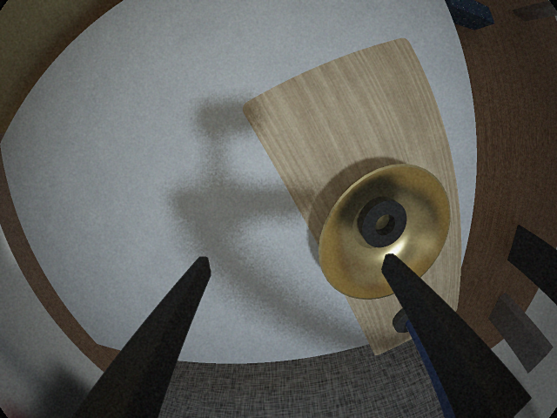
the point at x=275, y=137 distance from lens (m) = 0.25
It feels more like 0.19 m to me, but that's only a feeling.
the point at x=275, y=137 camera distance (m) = 0.25
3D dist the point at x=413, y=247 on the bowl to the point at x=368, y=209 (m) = 0.11
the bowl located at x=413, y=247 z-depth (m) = 0.28
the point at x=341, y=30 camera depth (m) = 0.2
